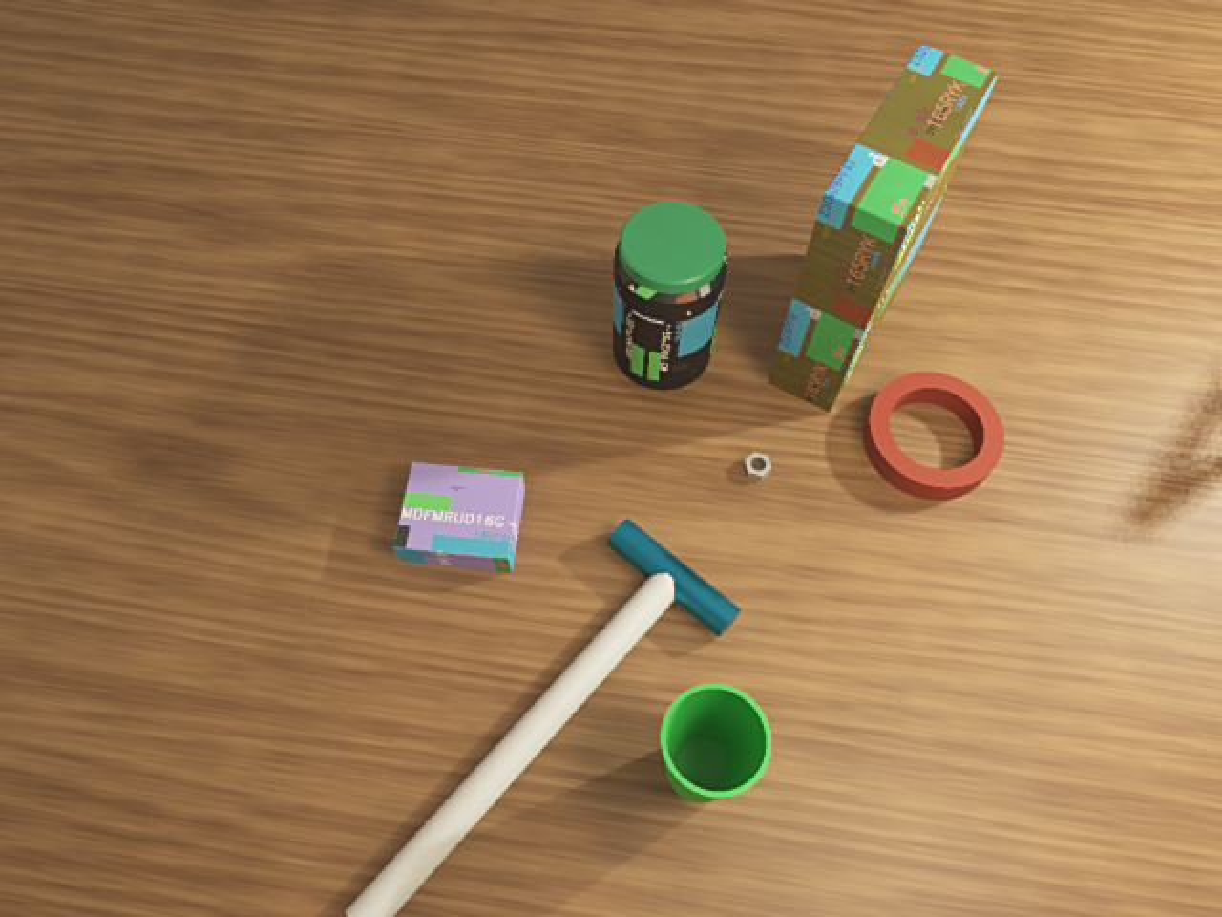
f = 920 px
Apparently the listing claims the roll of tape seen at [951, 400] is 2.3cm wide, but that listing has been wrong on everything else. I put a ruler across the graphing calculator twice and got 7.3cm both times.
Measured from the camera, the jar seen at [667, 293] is 66.7cm away.
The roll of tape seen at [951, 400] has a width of 10.6cm.
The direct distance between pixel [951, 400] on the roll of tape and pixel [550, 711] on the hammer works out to 41.6cm.
